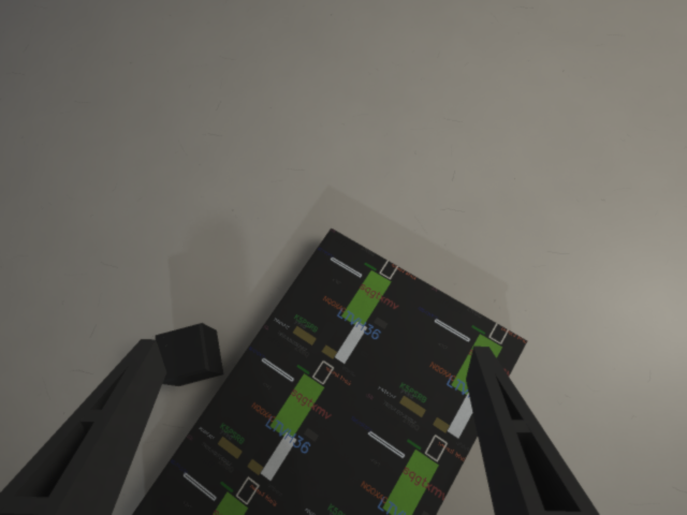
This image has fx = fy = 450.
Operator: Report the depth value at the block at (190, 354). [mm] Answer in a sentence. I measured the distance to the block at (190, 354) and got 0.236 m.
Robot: It's 236 mm away.
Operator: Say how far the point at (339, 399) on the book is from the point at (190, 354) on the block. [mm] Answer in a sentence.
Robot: I get 81 mm.
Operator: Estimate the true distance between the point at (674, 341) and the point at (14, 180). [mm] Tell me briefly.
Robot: Straight line: 420 mm.
